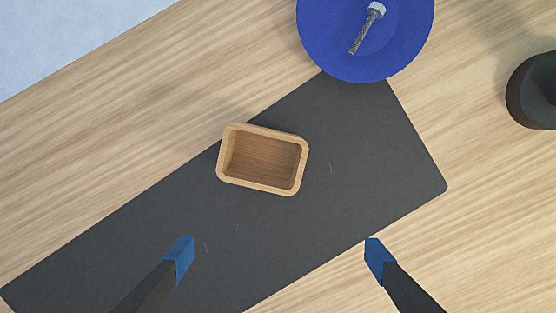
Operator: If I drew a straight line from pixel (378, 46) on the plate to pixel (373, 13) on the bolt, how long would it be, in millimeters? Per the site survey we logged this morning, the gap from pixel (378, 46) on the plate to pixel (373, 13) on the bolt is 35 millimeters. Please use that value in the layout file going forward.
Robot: 35 millimeters
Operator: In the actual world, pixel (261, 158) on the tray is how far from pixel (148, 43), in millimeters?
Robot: approx. 190 millimeters
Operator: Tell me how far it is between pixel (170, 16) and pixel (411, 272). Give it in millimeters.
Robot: approx. 437 millimeters
